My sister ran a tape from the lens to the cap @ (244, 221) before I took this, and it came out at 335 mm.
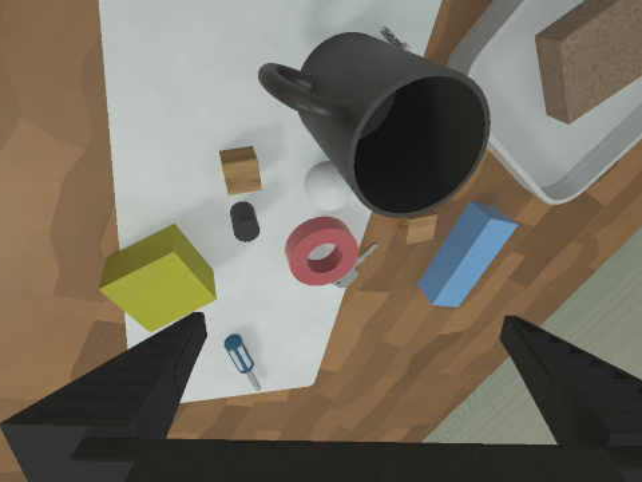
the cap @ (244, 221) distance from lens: 335 mm
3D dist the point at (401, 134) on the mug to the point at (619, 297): 613 mm
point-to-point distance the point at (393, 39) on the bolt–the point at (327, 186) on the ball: 130 mm
